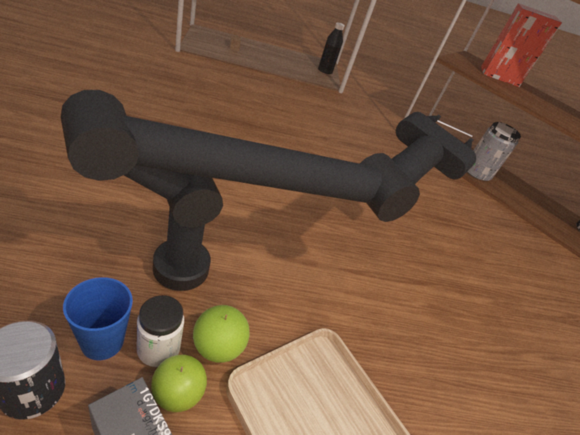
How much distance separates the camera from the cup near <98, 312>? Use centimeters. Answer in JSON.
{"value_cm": 59.4}
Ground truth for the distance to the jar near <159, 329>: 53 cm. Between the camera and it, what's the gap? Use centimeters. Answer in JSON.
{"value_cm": 53}
